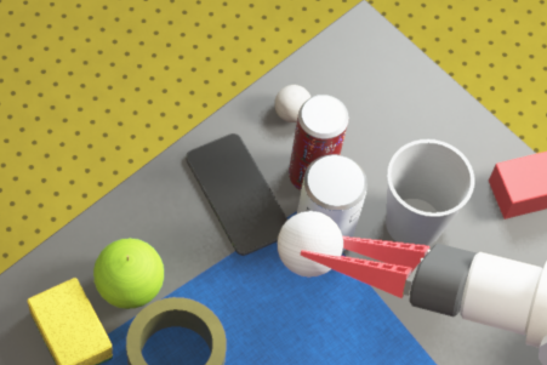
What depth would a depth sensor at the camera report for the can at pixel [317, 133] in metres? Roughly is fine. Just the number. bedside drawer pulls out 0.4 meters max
1.5
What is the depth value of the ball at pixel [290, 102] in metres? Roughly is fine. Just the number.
1.6
